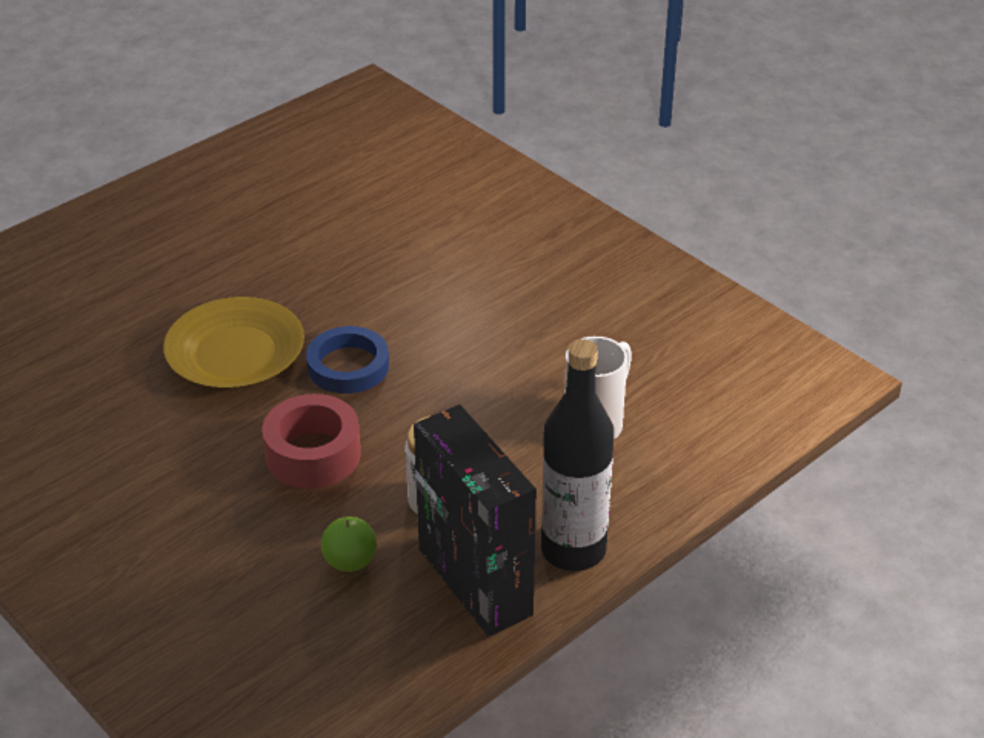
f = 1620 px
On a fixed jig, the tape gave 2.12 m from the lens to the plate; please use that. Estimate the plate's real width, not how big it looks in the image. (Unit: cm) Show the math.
Distance ≈ 212.0 cm (from the question)
Edge pixels: (165, 342), (302, 342)
Size in the image = 302 - 165 = 137 px
Actual size = distance · size in the image / focal length = 212.0 · 137 / 1620 = 17.9 cm
